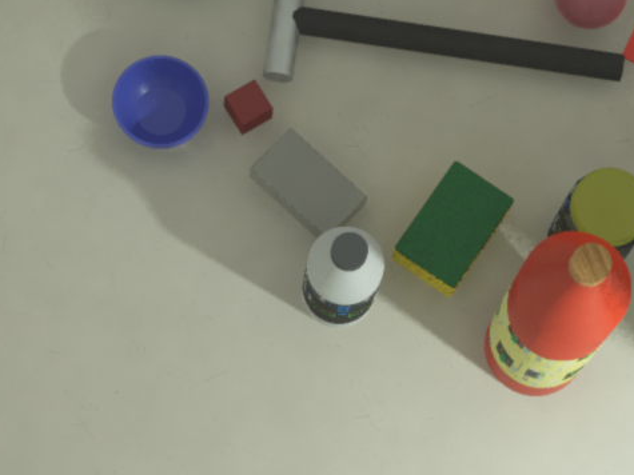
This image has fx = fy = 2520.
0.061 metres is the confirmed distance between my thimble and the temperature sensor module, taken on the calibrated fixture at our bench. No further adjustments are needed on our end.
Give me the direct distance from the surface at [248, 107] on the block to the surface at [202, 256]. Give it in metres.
0.14
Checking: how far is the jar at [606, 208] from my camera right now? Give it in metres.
2.07
